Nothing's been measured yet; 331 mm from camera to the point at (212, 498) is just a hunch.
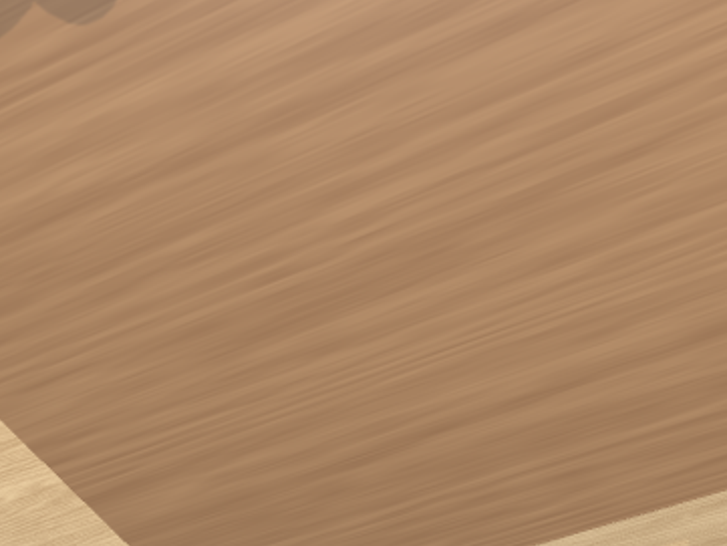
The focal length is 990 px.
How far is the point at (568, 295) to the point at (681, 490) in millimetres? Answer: 109
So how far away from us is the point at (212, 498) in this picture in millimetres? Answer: 394
